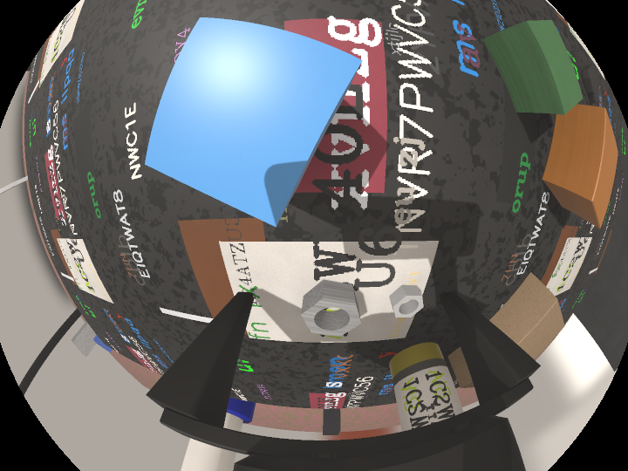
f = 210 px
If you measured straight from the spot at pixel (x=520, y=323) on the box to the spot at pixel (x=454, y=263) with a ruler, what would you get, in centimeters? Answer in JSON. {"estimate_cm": 8.8}
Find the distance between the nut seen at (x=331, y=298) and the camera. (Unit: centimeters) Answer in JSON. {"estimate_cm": 8.6}
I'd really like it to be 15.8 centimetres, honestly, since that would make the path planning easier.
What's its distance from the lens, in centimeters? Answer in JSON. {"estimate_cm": 8.6}
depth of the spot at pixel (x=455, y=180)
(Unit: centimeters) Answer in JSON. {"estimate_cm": 7.3}
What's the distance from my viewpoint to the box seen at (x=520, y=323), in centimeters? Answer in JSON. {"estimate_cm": 8.5}
